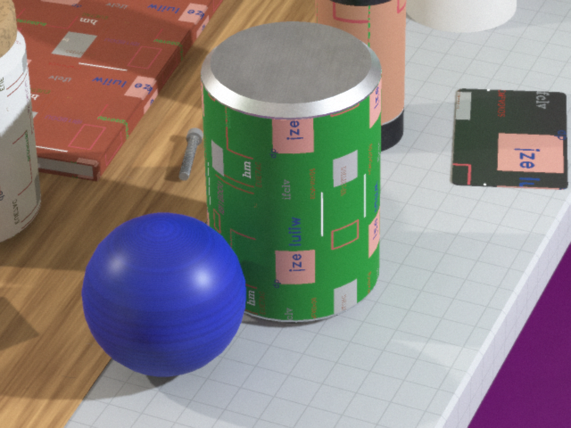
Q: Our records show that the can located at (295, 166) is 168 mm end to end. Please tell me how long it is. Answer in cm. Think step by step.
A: Physical size: about 16.8 cm (your figure)
No estimate is needed, so the answer is 16.8 cm.
